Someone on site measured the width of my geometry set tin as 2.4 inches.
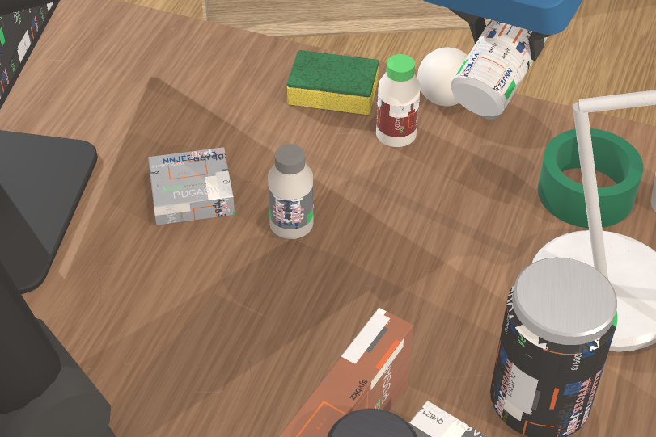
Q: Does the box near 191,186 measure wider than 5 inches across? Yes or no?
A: no
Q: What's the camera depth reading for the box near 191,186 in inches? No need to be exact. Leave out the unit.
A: 47
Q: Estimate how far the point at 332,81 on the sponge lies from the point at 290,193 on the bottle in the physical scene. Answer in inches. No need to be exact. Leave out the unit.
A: 9
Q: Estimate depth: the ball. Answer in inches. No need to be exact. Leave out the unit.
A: 50
